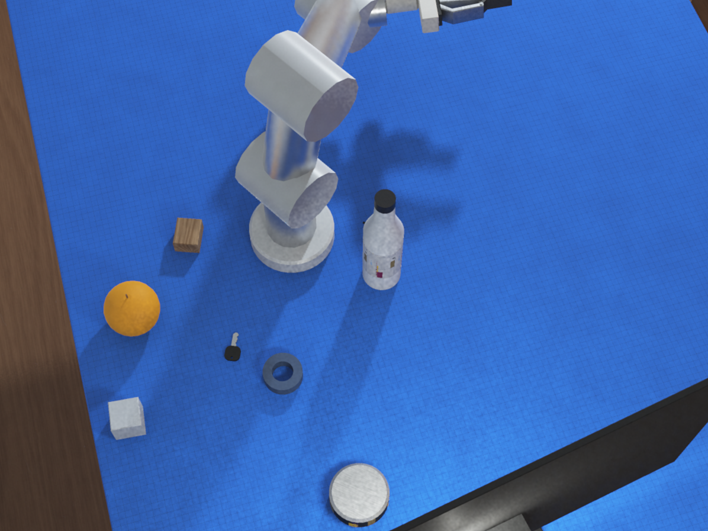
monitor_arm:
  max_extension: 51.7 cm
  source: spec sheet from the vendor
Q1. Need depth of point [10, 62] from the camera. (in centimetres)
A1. 280.6 cm

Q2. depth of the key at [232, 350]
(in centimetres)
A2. 171.1 cm

